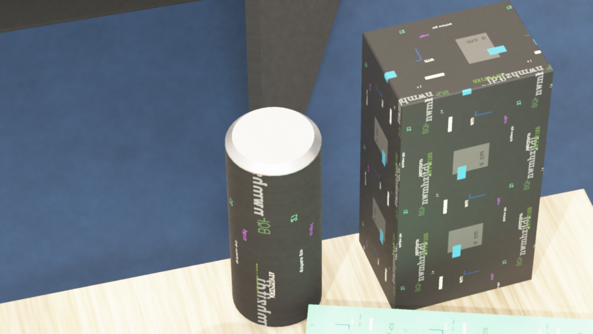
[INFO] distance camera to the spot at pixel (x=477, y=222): 1160 mm.
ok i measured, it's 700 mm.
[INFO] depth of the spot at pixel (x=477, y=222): 700 mm.
